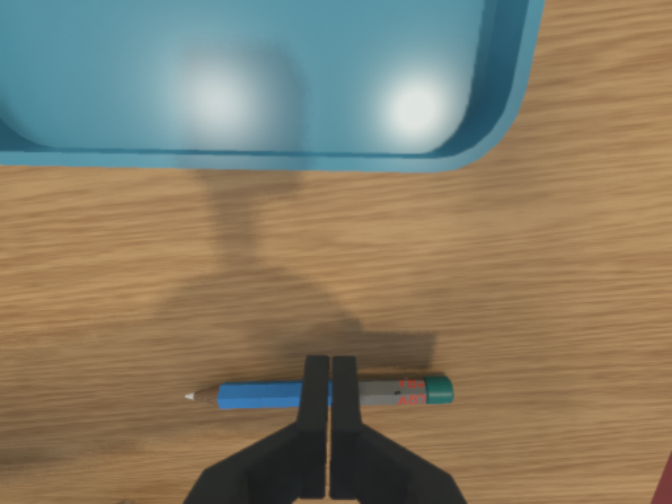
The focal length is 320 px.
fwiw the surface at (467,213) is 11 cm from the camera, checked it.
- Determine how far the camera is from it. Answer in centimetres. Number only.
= 11
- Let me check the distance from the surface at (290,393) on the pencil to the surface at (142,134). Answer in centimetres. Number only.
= 10.8
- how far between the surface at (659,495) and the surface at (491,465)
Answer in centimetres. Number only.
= 193.5
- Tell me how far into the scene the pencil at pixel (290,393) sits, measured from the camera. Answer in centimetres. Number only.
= 13
